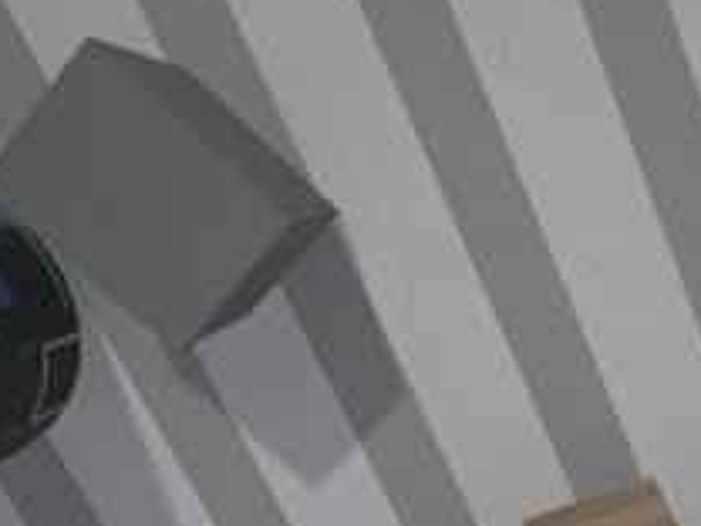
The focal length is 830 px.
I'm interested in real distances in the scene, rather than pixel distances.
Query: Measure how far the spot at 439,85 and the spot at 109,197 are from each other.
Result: Approx. 7.1 centimetres
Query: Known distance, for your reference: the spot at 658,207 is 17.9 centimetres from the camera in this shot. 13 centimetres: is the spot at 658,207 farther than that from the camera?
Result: Yes
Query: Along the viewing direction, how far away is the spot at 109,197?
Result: Approx. 15.6 centimetres
